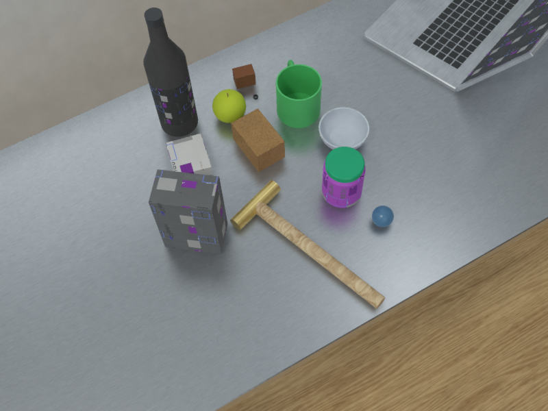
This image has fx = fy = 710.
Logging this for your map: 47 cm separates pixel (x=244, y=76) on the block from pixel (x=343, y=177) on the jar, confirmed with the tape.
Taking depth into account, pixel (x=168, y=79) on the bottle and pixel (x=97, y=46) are 60.1 cm apart.
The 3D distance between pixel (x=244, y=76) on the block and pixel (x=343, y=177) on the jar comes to 47 cm.
